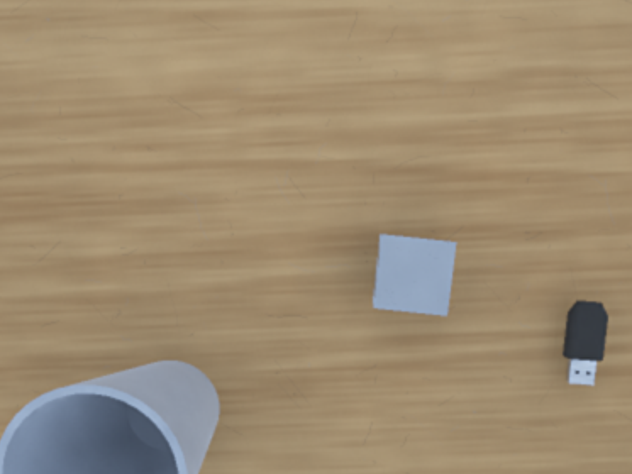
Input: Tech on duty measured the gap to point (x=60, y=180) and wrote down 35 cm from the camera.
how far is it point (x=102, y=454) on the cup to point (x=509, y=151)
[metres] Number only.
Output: 0.268
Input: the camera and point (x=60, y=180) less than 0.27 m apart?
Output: No
